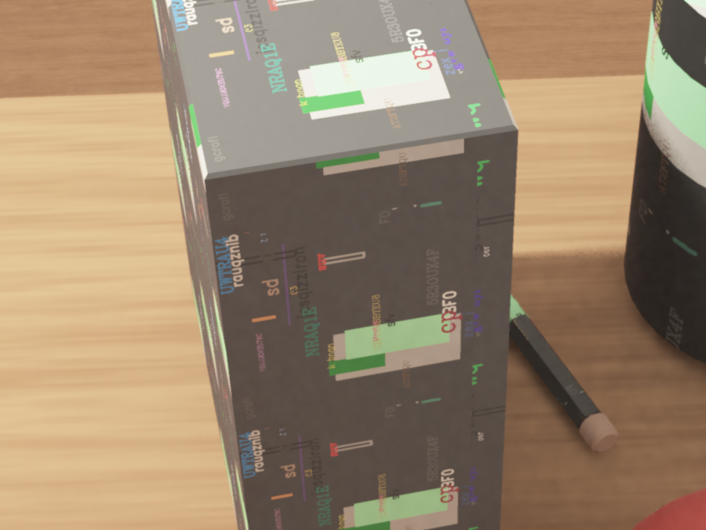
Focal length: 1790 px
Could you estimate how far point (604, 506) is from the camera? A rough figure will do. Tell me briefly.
Estimated at 52 centimetres.

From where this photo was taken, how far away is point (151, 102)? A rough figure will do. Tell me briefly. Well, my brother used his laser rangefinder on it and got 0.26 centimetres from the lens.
About 65 centimetres, going by the photo. Is 0.26 centimetres a typo?

